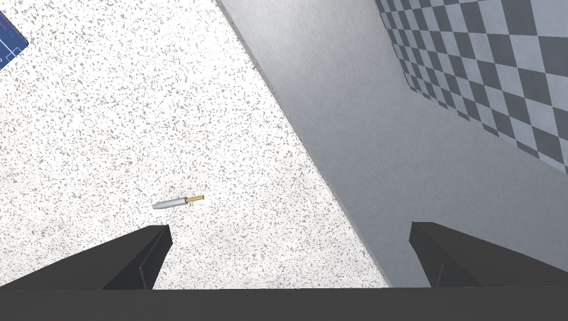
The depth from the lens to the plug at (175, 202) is 284 mm.
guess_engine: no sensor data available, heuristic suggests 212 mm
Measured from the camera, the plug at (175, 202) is 284 mm away.
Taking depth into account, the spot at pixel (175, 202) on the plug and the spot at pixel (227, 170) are 62 mm apart.
